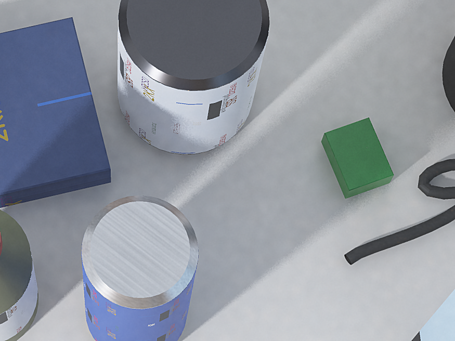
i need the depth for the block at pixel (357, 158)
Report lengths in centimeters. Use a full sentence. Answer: The range from the camera to the block at pixel (357, 158) is 90.6 cm.
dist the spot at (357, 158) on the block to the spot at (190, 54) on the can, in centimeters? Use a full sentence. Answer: Measured in 3D, the distance from the spot at (357, 158) on the block to the spot at (190, 54) on the can is 13.4 cm.
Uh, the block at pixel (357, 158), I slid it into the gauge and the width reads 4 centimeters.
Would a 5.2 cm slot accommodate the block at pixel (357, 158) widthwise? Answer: yes
